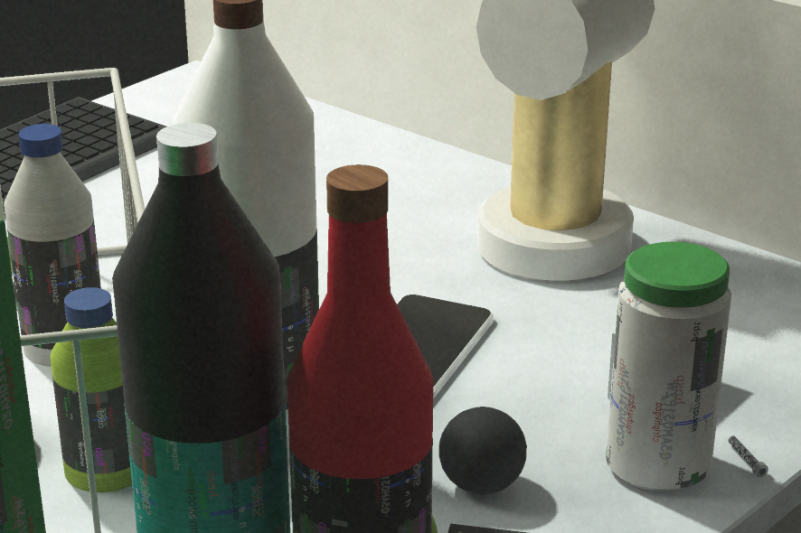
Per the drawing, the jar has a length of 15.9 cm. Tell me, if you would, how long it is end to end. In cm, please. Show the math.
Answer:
Actual size = 15.9 cm (from the question)
Answer: 15.9 cm
